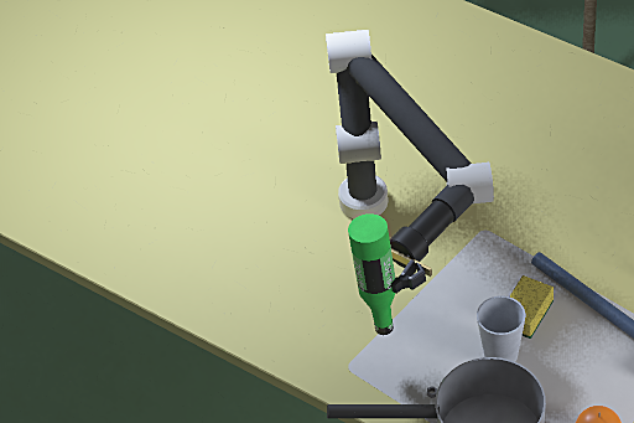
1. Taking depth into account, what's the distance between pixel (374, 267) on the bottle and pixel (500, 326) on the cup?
0.3 m
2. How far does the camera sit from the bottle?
2.85 m
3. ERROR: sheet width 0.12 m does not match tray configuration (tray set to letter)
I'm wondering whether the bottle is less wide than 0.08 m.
Yes
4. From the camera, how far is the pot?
2.98 m
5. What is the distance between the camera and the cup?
3.04 m
